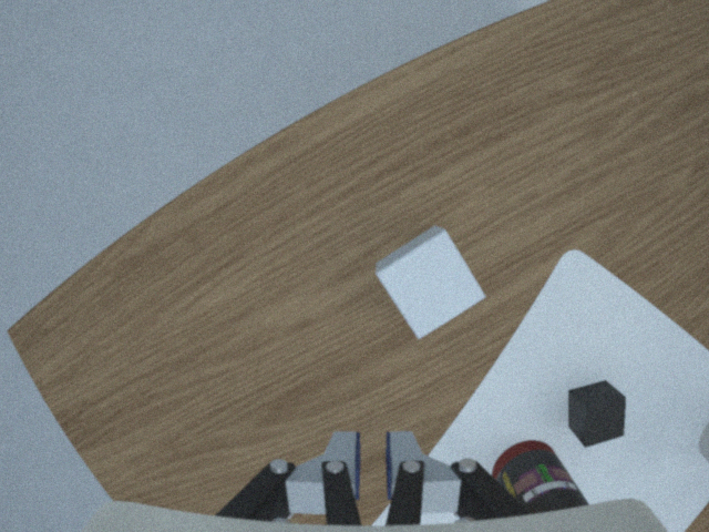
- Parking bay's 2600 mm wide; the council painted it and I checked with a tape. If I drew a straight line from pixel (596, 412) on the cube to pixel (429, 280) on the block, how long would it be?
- 159 mm.
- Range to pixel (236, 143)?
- 879 mm.
